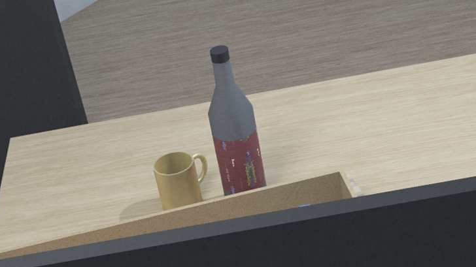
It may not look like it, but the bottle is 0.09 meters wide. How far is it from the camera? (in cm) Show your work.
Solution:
True size = 9.0 cm (your figure)
Edges: (210, 123), (253, 114)
Apparent size = √((253 − 210)² + (123 − 114)²) = 44 px
Focal length ≈ 1010 px
Depth = focal length × true size ÷ apparent size = 1010 × 9.0 ÷ 44 = 206.6 cm
